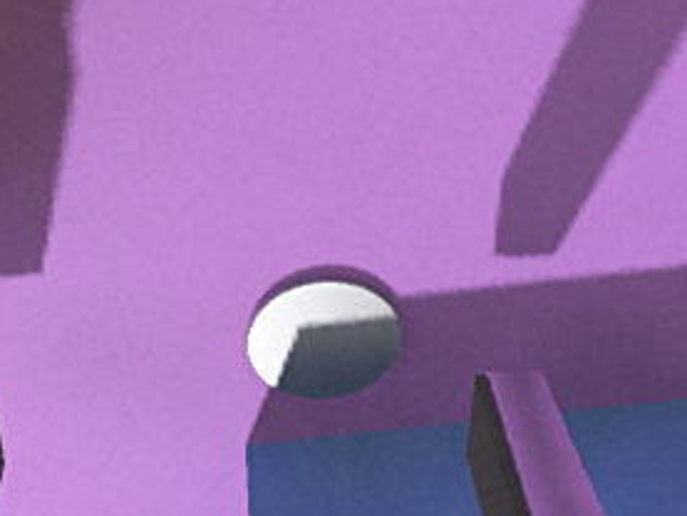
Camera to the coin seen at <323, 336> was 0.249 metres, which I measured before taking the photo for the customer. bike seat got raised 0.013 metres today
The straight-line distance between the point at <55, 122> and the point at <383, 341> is 0.083 metres.
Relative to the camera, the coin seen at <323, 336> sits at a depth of 0.249 metres.
